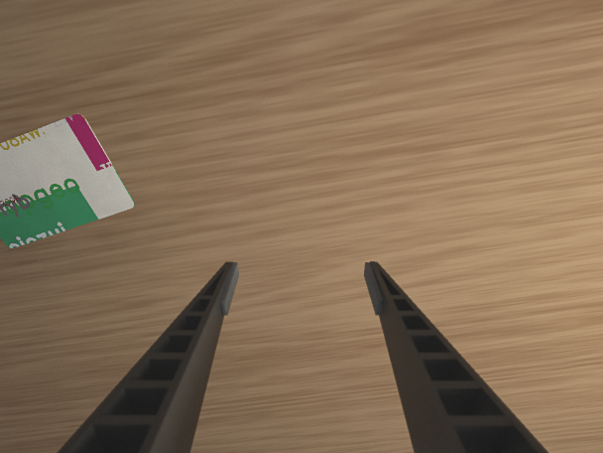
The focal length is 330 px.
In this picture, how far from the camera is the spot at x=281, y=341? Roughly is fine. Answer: approximately 23 cm
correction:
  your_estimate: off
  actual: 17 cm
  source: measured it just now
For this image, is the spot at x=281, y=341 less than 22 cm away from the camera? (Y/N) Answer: Y
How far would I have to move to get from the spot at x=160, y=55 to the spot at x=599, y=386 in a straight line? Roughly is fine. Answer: approximately 28 cm
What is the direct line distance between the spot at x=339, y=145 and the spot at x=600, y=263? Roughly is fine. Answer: approximately 14 cm
